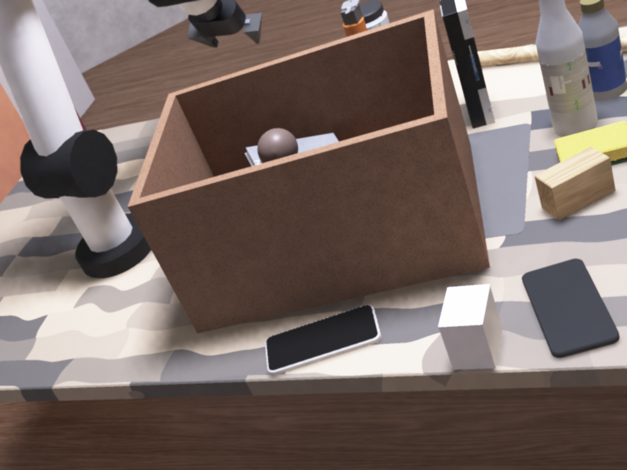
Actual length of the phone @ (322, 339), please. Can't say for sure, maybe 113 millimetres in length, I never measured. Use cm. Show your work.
Distance from the camera: about 114.6 cm
Endpoints: (266, 357), (377, 322)
Size in pixels = sqrt((377 - 266)^2 + (357 - 322)^2) = 116 px
Focal length: about 920 px
Actual size = distance from the camera * size in pixels / focal length = 114.6 * 116 / 920 = 14.4 cm
